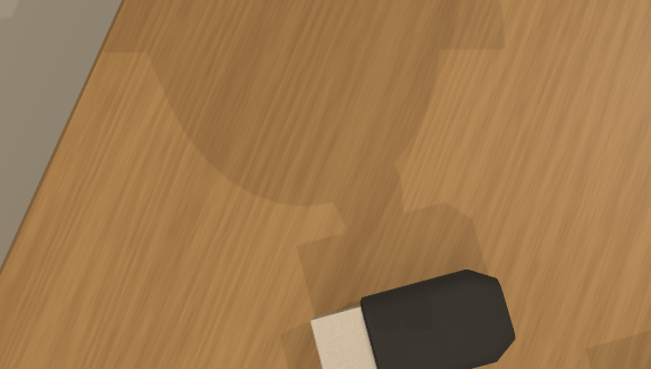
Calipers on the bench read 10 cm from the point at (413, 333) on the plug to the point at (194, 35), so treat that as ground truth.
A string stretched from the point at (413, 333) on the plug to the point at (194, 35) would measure 10 cm.
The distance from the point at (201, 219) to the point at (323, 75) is 5.1 cm.
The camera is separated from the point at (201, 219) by 17.5 cm.
